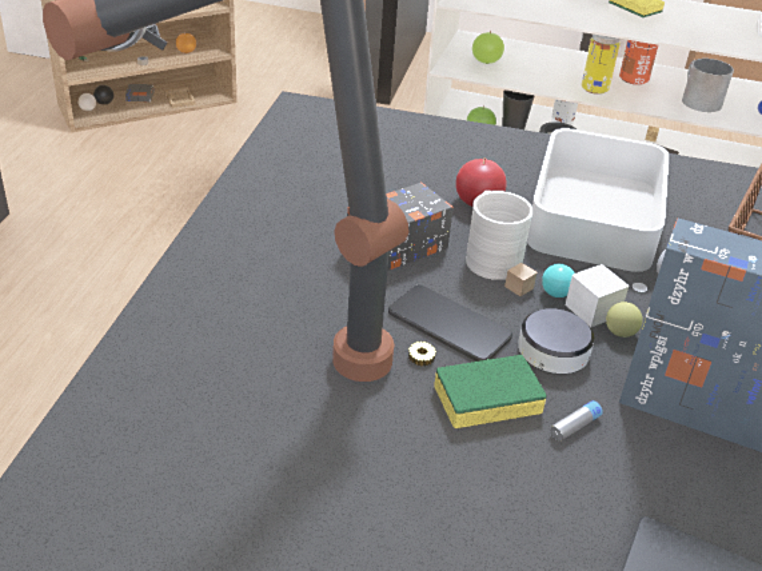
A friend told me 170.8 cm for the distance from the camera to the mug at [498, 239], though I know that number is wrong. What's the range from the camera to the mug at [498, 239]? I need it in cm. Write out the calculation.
Physical size: about 11.6 cm
Edges: (491, 277), (505, 192)
Size in the image = sqrt((505 - 491)^2 + (277 - 192)^2) = 86 px
Focal length: about 920 px
Distance = focal length * physical size / size in the image = 920 * 11.6 / 86 = 124.1 cm
